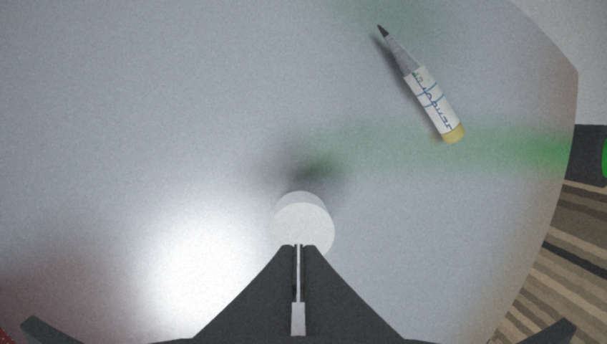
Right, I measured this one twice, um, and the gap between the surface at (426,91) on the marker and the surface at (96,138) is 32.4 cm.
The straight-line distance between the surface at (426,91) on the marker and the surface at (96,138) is 32.4 cm.
